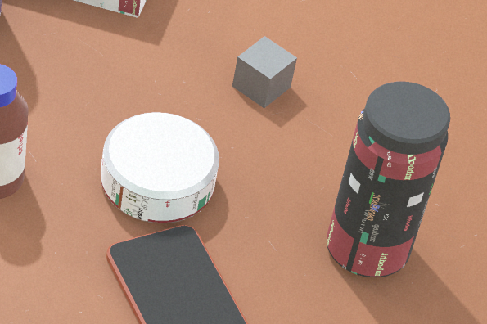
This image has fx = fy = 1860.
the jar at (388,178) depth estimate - 4.1 ft
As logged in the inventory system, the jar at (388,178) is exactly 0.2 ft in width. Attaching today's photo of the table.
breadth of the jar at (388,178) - 0.2 ft
